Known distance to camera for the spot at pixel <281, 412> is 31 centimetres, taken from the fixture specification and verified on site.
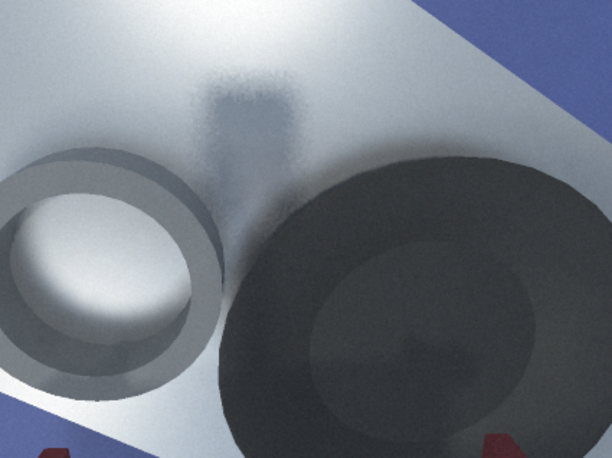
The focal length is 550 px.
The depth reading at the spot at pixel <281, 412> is 31 centimetres.
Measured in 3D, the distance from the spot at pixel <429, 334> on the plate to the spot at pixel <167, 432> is 16 centimetres.
